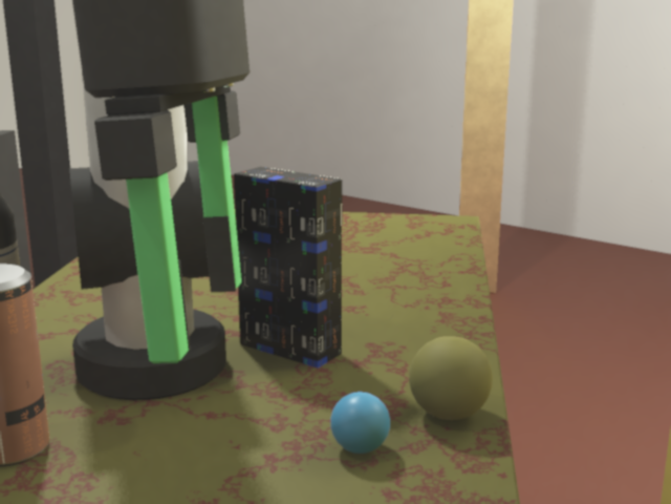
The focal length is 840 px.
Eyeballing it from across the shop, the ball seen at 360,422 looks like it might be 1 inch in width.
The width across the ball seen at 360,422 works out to 1.6 inches.
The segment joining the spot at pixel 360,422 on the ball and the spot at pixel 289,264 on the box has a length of 7.5 inches.
